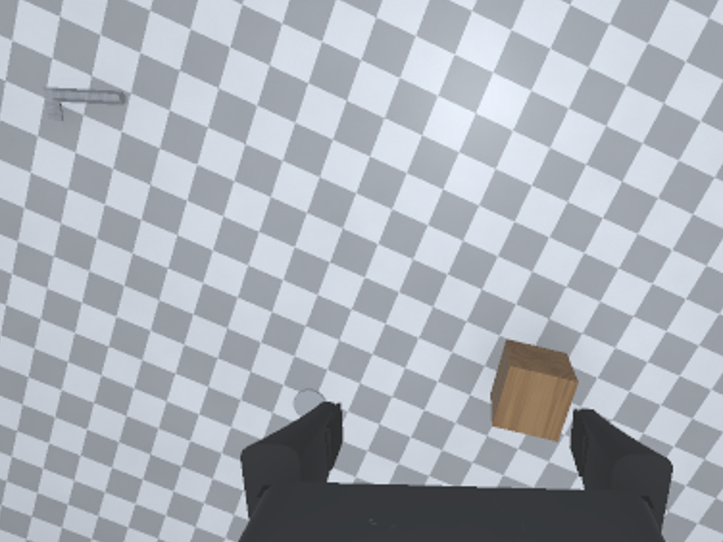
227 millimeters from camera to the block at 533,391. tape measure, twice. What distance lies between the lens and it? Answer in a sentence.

The depth is 227 millimeters.

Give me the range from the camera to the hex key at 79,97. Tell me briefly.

271 millimeters from the camera.

